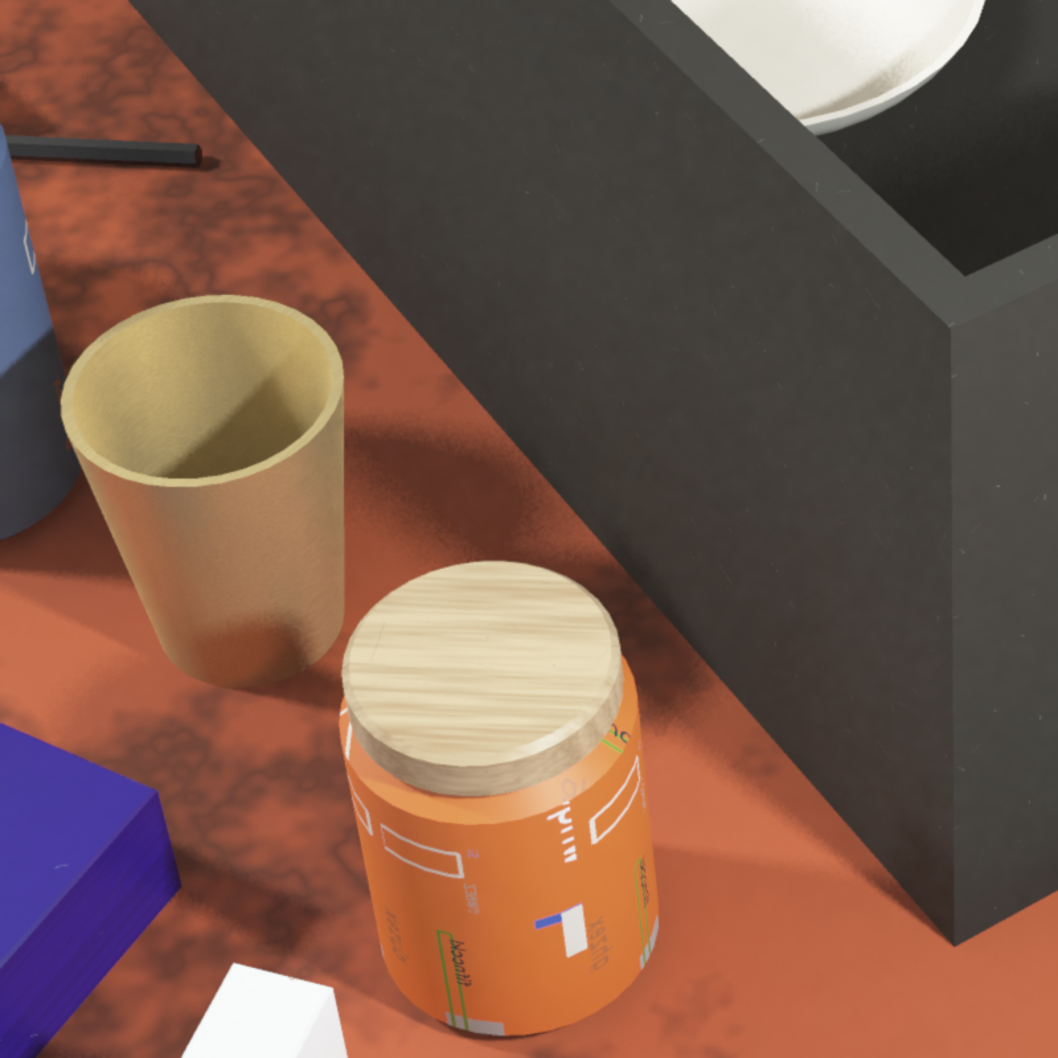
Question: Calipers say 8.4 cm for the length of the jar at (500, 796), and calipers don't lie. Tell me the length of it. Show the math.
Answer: True size = 8.4 cm, as given
No estimate is needed, so the answer is 8.4 cm.
